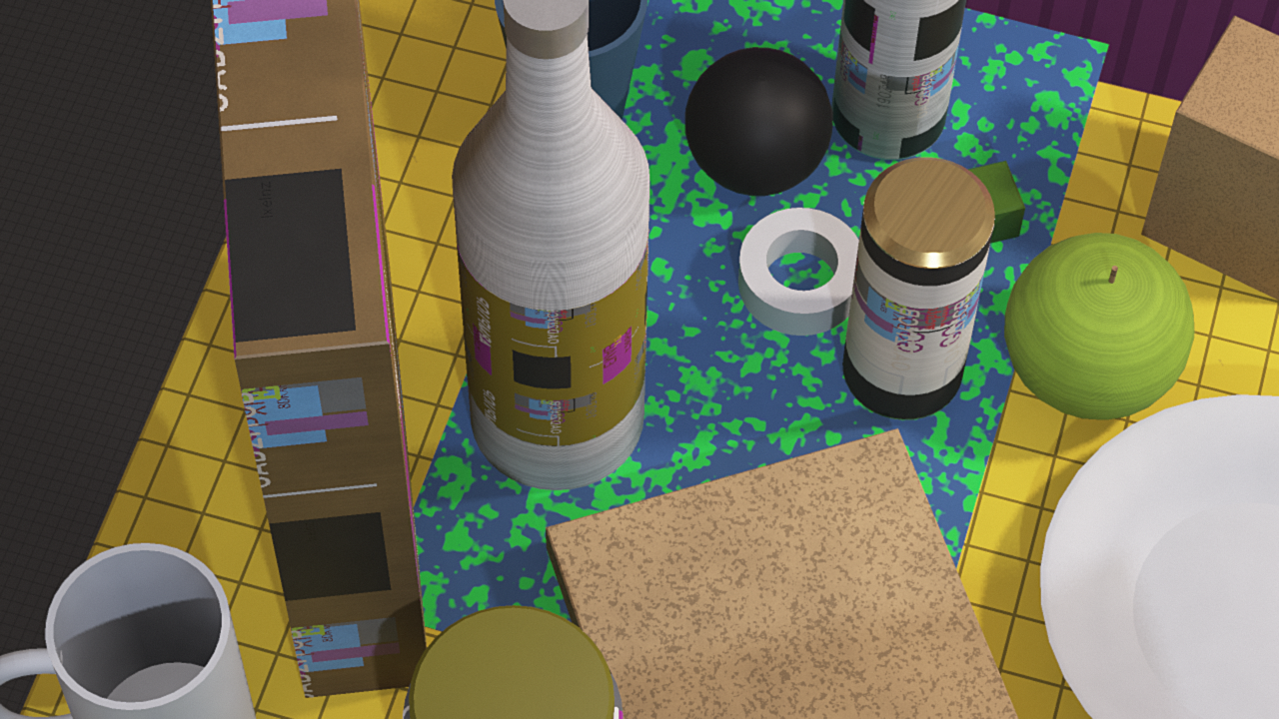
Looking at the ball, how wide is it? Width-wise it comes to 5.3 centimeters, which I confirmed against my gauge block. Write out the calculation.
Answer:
True size = 5.3 cm (your figure)
Answer: 5.3 cm
